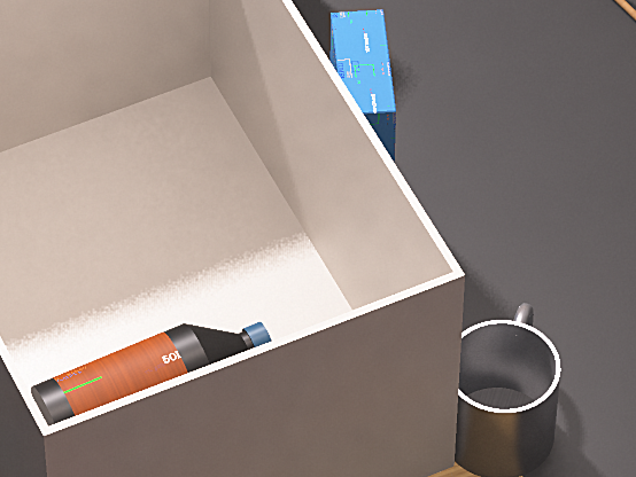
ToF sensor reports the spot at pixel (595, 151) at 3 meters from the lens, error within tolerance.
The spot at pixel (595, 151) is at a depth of 3 meters.
